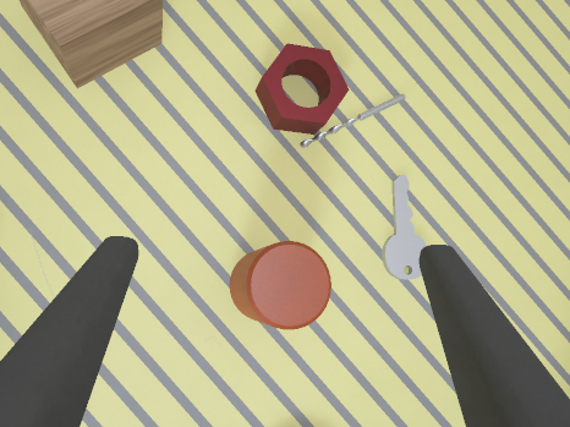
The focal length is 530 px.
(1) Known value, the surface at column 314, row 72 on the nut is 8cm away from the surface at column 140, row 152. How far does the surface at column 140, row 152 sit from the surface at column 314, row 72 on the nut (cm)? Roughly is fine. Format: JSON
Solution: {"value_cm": 8}
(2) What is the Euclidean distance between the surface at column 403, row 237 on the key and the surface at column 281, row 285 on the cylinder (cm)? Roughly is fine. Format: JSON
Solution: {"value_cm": 8}
